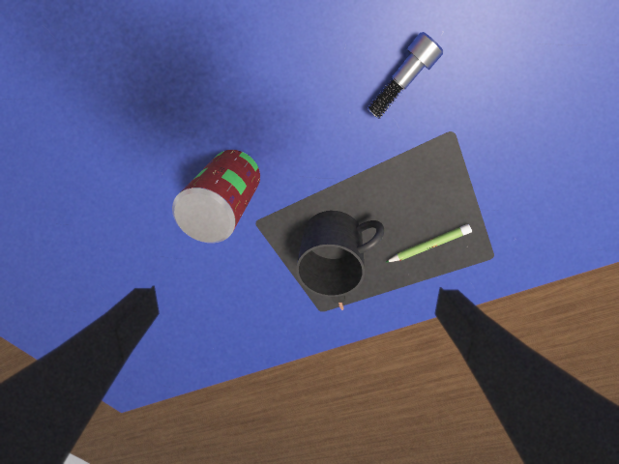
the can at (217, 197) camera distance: 30.9 cm
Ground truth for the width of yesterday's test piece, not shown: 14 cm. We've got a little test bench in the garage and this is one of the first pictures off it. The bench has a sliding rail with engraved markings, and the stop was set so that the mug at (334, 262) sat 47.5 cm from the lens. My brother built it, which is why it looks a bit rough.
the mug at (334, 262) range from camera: 47.5 cm
